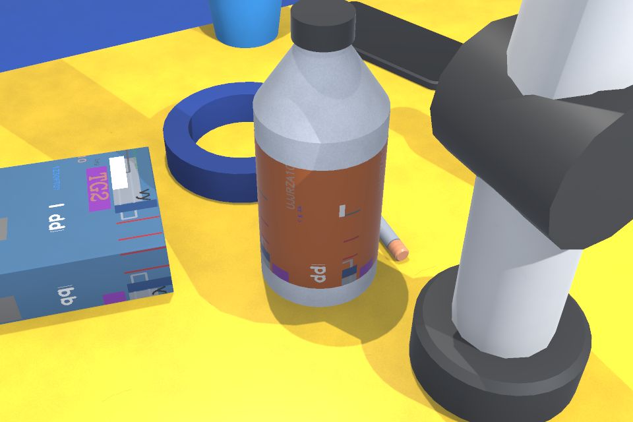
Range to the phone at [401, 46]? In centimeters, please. 63.6cm.
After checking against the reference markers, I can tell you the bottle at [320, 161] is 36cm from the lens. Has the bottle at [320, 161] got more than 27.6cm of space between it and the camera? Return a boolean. True
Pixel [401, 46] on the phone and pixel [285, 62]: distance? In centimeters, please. 29.7cm.
